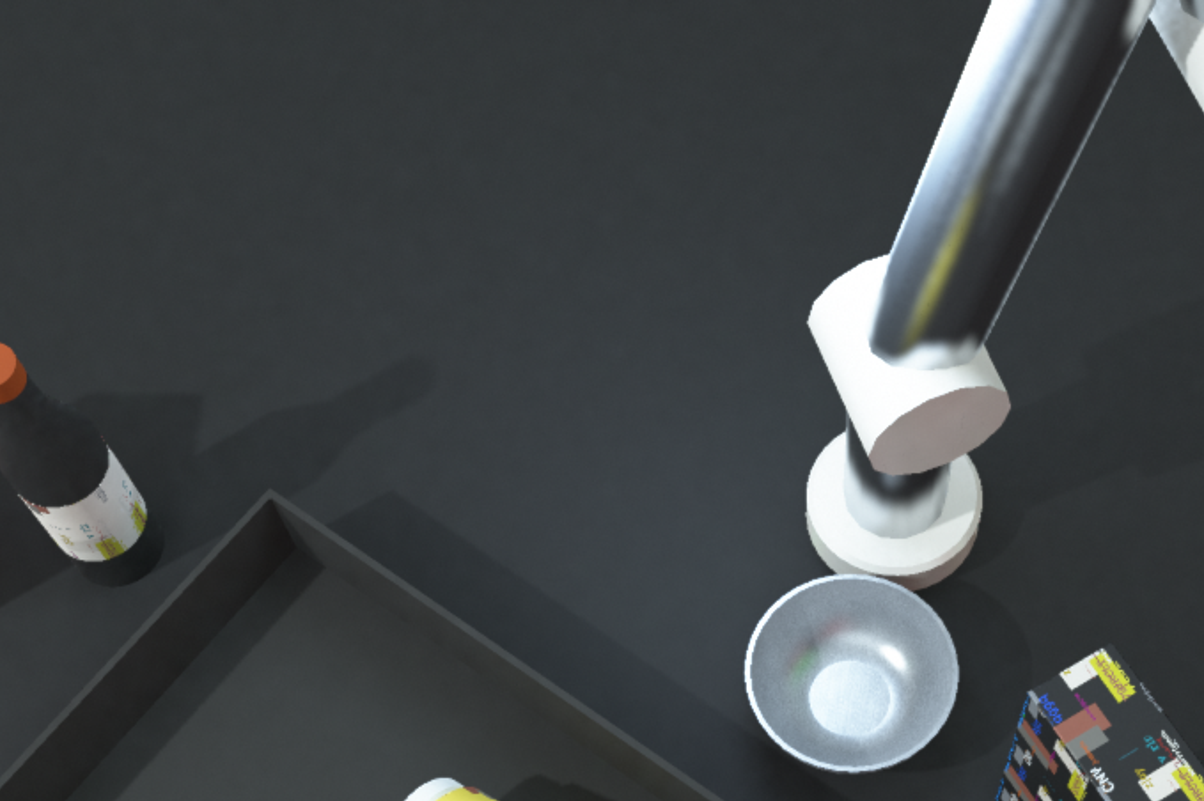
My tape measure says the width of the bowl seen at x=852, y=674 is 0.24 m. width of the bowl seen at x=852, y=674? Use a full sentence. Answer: The width across the bowl seen at x=852, y=674 works out to 0.24 m.
